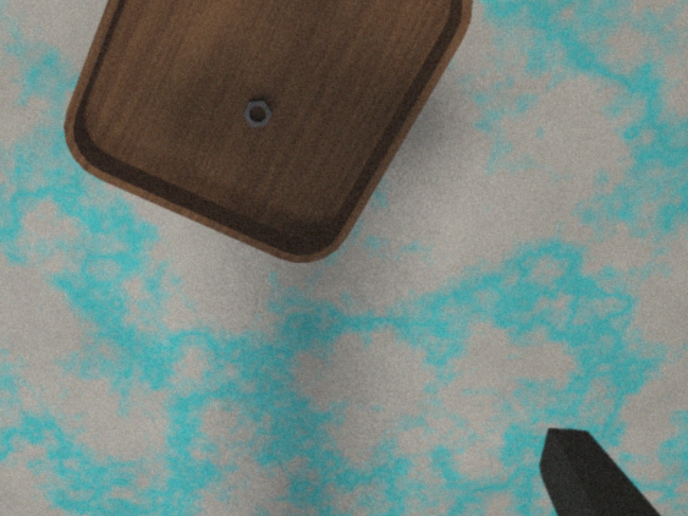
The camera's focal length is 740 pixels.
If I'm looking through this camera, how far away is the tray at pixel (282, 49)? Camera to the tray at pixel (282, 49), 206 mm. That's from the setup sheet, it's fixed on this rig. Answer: 206 mm.
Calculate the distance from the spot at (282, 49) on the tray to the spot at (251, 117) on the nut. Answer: 21 mm.
